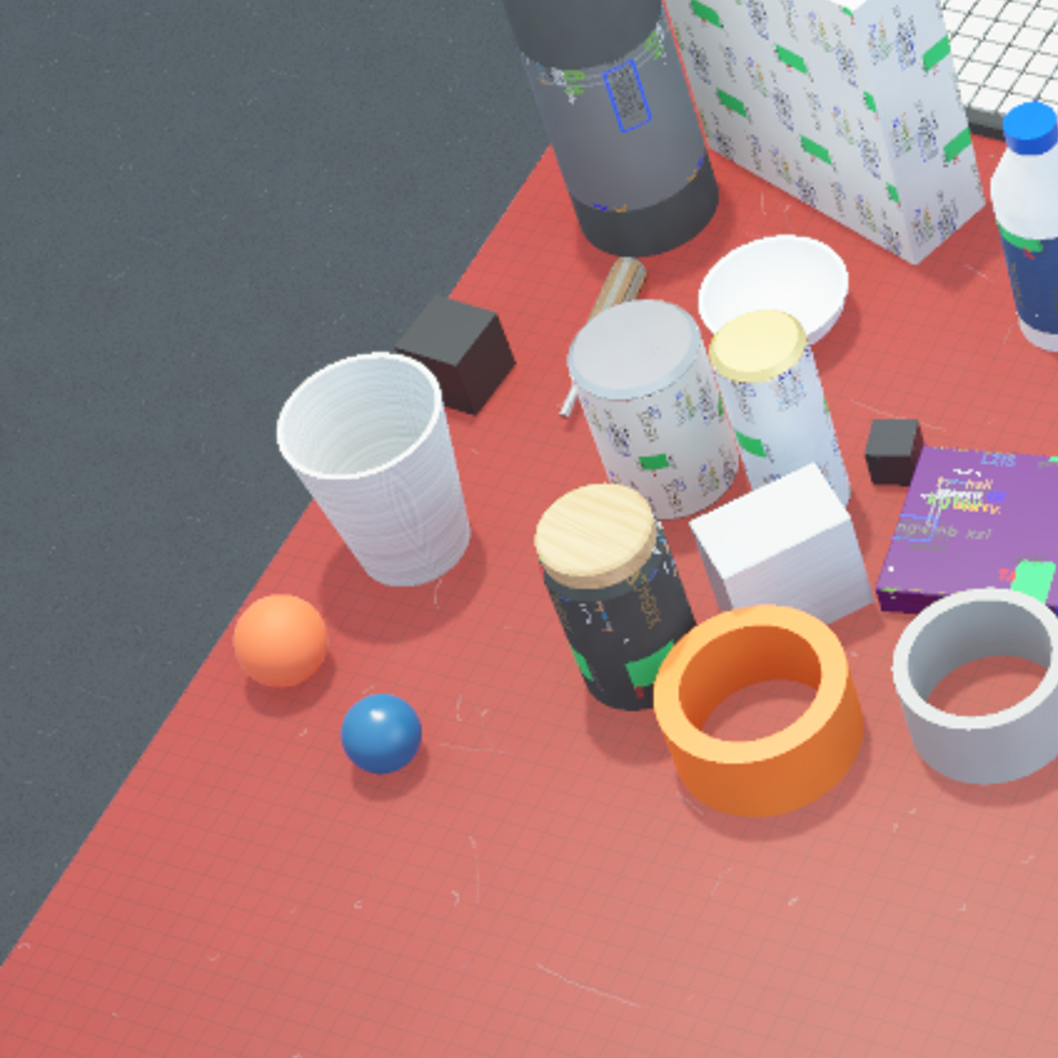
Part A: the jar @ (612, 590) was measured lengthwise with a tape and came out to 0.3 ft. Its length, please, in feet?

0.3

